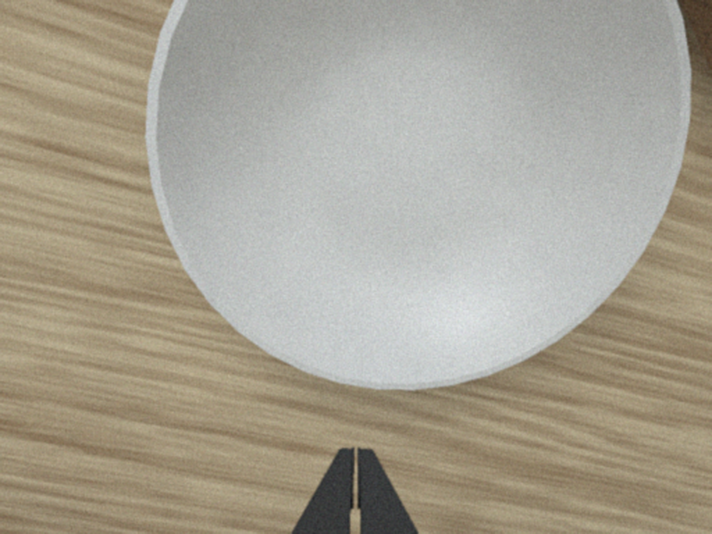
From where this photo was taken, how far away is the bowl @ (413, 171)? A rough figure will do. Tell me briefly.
The bowl @ (413, 171) sits 7 inches from the camera.
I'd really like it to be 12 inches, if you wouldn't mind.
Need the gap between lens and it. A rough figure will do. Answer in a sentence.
In camera coordinates, the bowl @ (413, 171) has a depth of 7 inches.
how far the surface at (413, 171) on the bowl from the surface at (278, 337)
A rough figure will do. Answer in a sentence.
A string stretched from the surface at (413, 171) on the bowl to the surface at (278, 337) would measure 3 inches.
